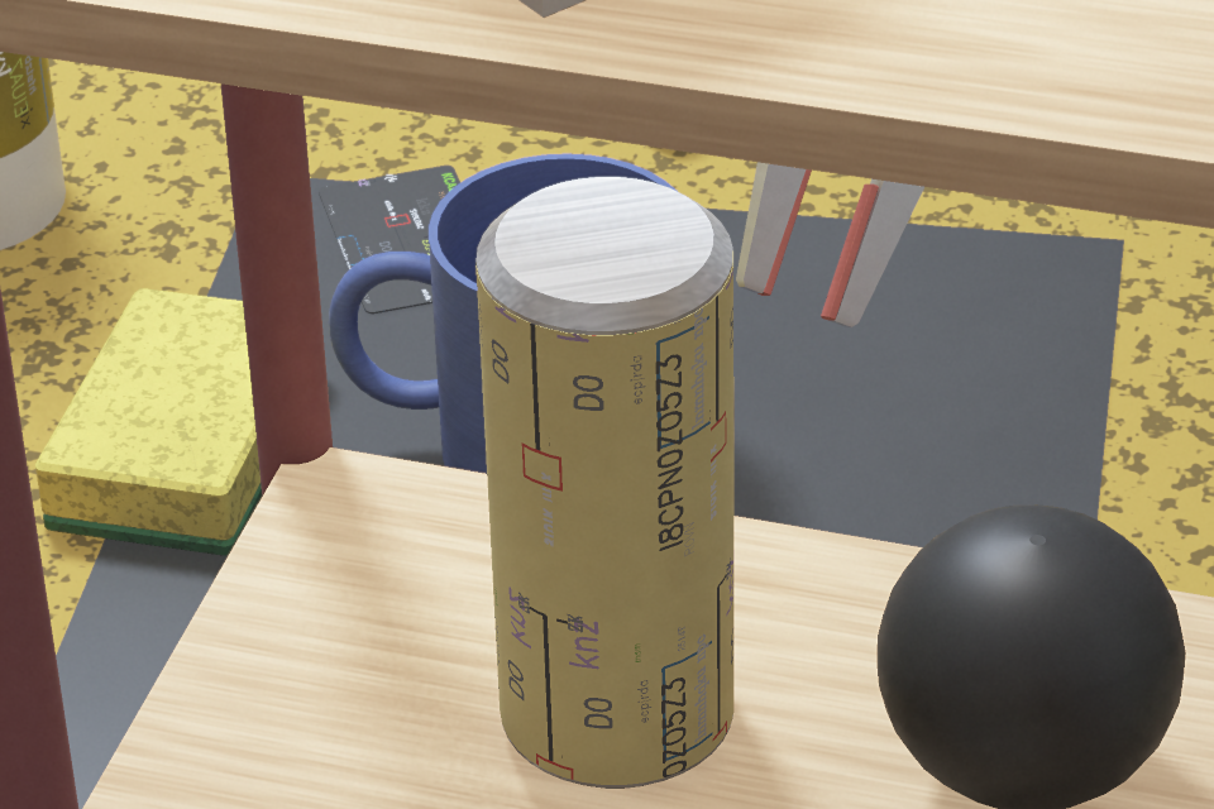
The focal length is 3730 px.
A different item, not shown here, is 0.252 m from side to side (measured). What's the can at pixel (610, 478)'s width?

0.052 m

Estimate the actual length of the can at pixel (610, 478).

0.139 m

